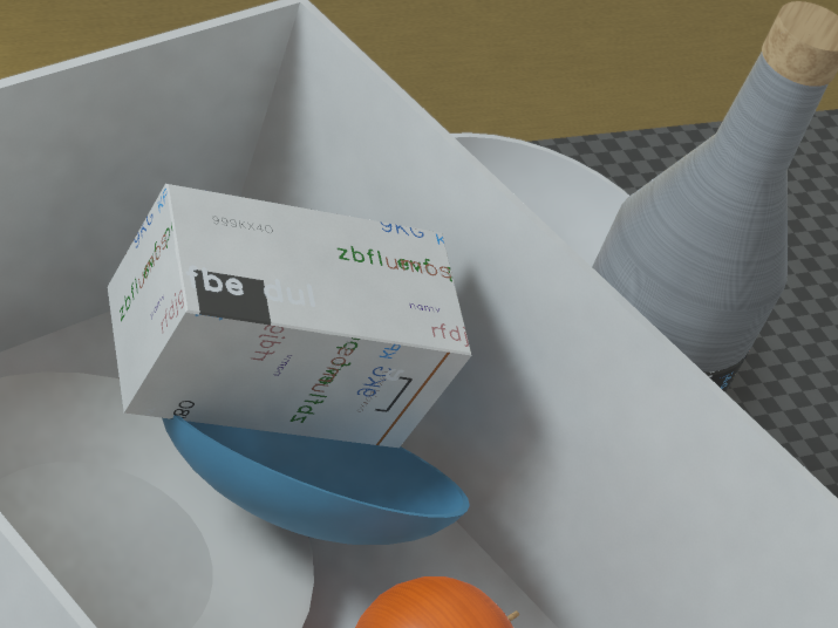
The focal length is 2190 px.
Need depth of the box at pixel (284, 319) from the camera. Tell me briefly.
34.1 in from the camera.

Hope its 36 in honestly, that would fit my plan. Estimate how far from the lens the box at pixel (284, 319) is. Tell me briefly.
Roughly 34.1 in from the viewpoint.

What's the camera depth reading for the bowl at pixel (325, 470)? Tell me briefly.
Its depth is about 39.3 in.

